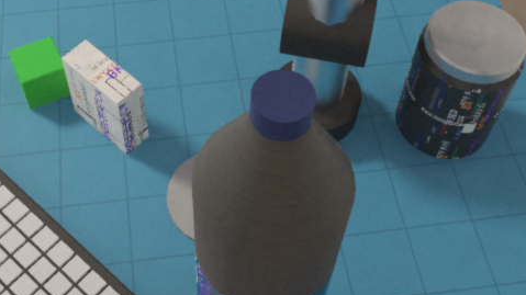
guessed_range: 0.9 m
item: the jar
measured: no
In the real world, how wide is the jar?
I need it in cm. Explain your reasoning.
Distance: about 62.4 cm
Endpoints: (413, 56), (506, 102)
Apparent size = sqrt((506 - 413)^2 + (102 - 56)^2) = 104 px
Focal length: about 770 px
True size = distance * apparent size / focal length = 62.4 * 104 / 770 = 8.4 cm
